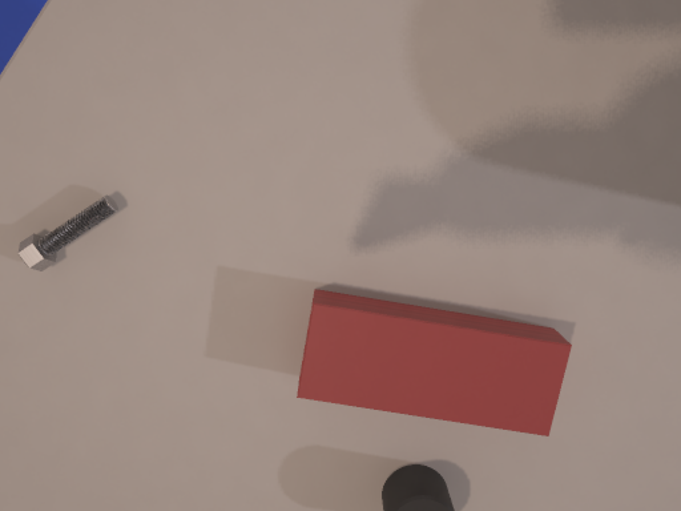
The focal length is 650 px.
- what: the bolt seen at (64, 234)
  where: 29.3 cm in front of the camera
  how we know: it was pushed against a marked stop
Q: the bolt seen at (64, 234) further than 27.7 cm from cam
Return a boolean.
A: true
